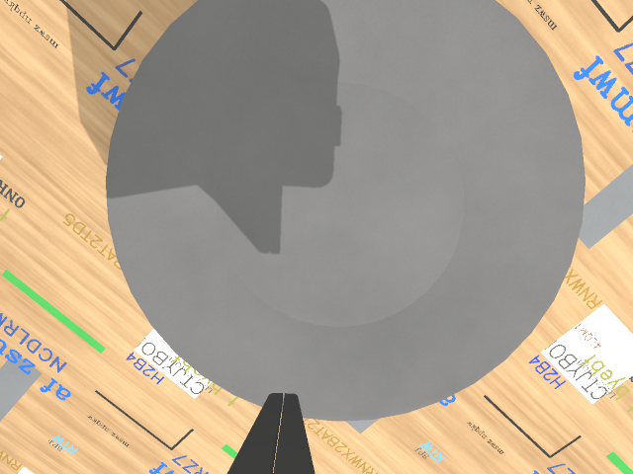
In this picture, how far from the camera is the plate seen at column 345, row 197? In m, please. 0.188
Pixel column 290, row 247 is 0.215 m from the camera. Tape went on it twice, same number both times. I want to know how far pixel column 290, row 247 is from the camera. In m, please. 0.215
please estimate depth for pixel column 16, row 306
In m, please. 0.238
